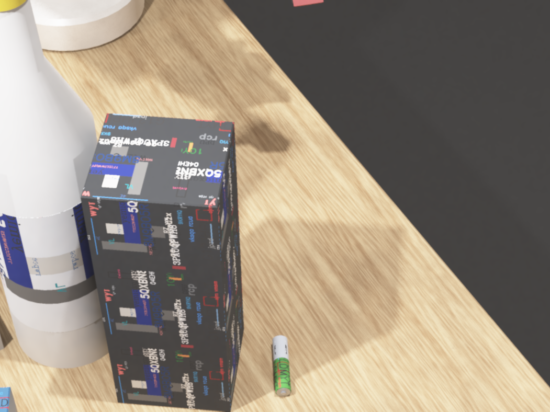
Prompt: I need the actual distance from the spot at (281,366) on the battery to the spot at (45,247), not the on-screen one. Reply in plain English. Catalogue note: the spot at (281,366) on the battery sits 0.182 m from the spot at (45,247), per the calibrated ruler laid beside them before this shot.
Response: I get 0.182 m.

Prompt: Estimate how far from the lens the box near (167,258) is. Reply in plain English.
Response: It's 0.697 m away.

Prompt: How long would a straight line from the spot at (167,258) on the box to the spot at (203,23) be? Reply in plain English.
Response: It comes to 0.439 m.

